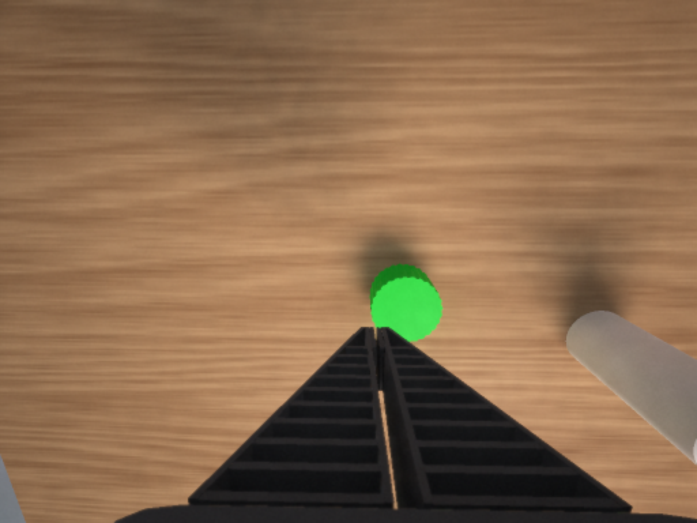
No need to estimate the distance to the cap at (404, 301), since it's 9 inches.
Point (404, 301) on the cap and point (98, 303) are 10 inches apart.
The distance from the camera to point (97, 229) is 10 inches.
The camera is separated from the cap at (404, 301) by 9 inches.
